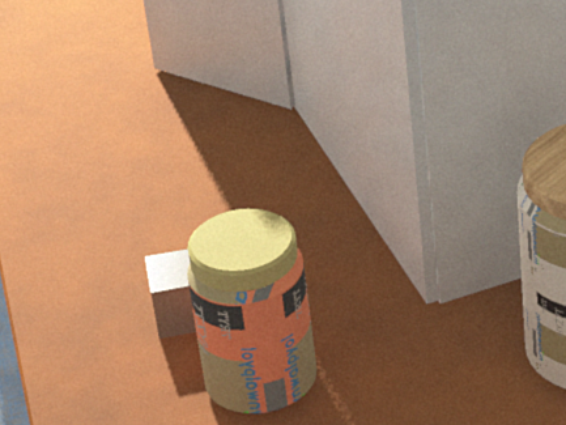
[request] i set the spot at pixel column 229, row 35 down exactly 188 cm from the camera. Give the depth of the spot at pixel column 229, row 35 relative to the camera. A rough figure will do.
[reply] 188 cm
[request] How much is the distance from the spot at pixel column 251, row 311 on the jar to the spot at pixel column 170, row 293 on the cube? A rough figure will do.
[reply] ~14 cm
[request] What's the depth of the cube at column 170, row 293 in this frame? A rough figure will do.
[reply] ~164 cm
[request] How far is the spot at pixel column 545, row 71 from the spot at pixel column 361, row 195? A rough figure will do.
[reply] ~24 cm
